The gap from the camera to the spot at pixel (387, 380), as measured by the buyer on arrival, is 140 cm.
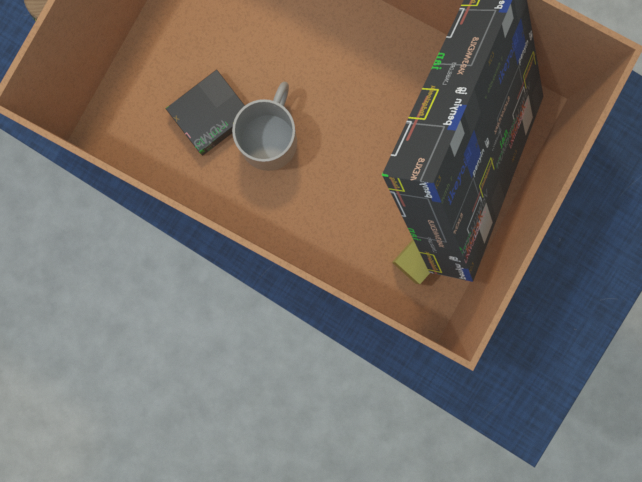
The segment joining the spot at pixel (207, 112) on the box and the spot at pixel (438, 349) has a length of 34.8 cm.
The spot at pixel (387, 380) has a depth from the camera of 140 cm.
